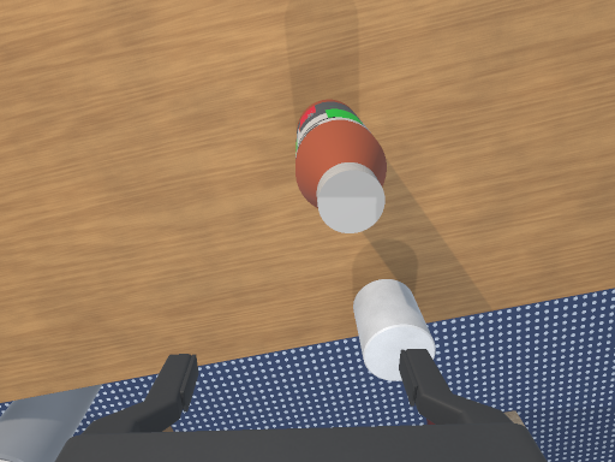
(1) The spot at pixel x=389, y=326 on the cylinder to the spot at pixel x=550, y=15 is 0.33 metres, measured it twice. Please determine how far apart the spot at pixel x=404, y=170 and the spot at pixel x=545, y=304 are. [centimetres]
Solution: 163.9
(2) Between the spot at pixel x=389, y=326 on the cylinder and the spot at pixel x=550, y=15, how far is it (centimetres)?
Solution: 33
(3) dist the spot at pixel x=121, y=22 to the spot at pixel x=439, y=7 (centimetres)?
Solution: 29.1
